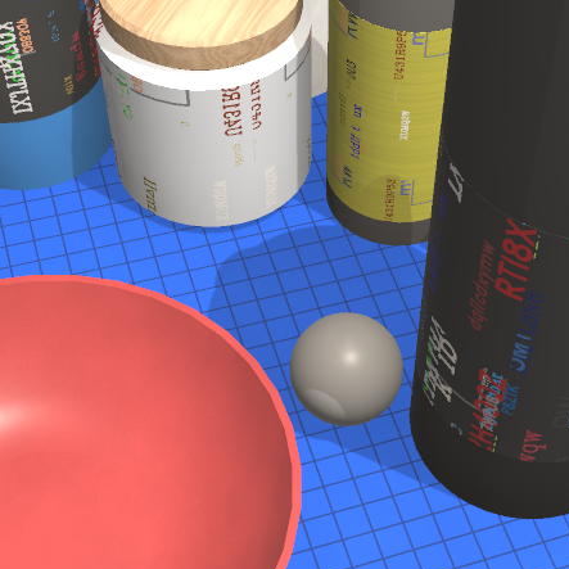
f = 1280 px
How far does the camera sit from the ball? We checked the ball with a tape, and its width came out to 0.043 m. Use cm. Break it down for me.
Real span ≈ 4.3 cm (given)
Endpoints: (306, 409), (386, 329)
Apparent span = sqrt((386 - 306)^2 + (409 - 329)^2) = 113 px
Distance = focal length * real span / apparent span = 1280 * 4.3 / 113 = 48.7 cm
